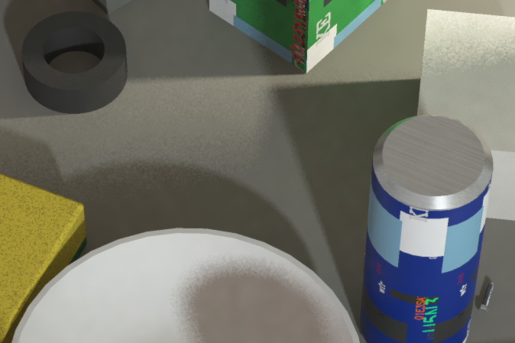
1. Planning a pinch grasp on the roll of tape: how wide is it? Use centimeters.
approx. 5.3 cm
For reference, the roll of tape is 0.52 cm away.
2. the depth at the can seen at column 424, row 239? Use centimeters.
approx. 100.3 cm
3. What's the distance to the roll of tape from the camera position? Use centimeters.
Roughly 116.4 cm. The 0.52 cm figure must have the wrong number or unit.
